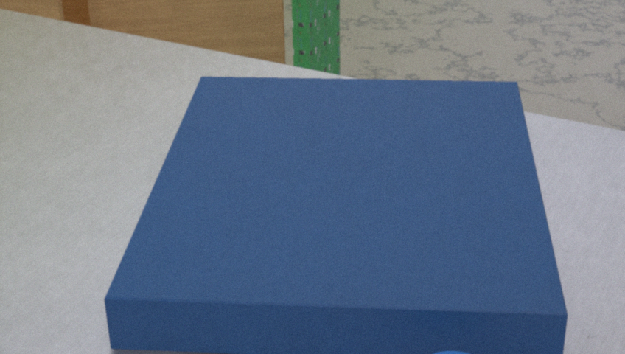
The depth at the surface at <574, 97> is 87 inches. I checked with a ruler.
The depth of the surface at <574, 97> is 87 inches.
